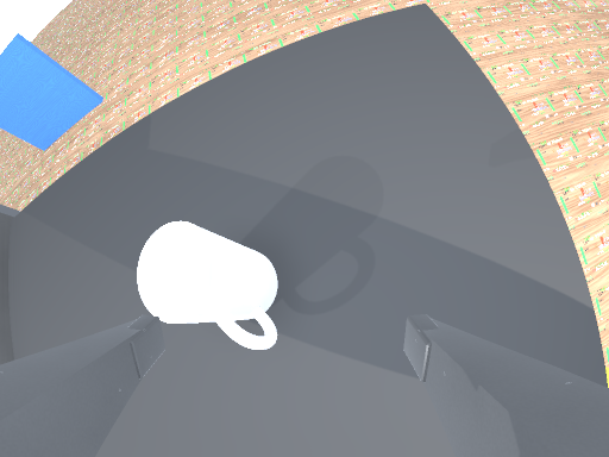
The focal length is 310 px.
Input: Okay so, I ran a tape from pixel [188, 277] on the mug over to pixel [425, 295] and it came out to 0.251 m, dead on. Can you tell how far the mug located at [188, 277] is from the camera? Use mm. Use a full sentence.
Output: The distance between the lens and the mug located at [188, 277] is 314 millimetres.
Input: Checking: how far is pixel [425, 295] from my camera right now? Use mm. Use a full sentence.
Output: The camera is separated from pixel [425, 295] by 306 millimetres.
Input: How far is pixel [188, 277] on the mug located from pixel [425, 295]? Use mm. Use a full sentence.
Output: The 3D distance between pixel [188, 277] on the mug and pixel [425, 295] comes to 251 millimetres.
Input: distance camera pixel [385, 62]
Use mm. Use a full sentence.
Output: Measured from the camera, pixel [385, 62] is 385 millimetres away.
